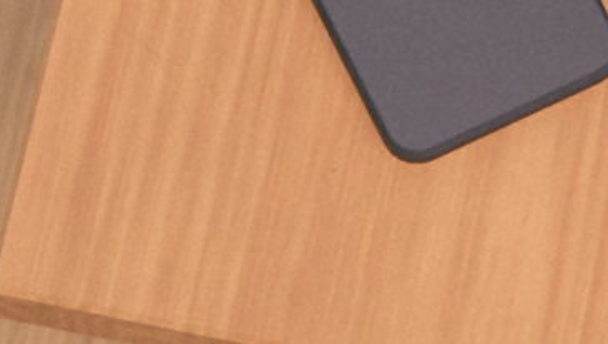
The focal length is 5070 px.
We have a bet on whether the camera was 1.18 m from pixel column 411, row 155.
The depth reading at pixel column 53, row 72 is 1.43 m.
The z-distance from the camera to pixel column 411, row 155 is 1.42 m.
